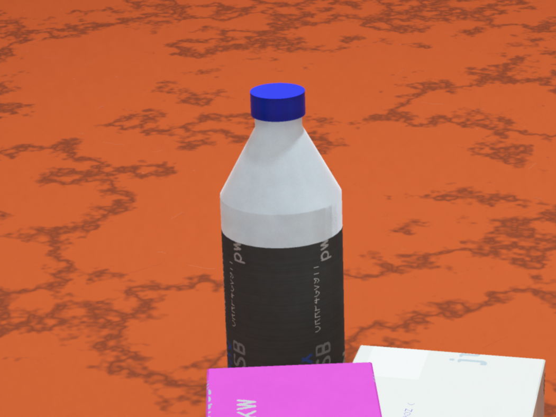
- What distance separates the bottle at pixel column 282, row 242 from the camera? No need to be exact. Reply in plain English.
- Somewhere near 91 centimetres.
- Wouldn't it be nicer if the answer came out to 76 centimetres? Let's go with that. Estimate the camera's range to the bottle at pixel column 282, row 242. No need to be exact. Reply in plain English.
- Roughly 91 centimetres from the viewpoint.
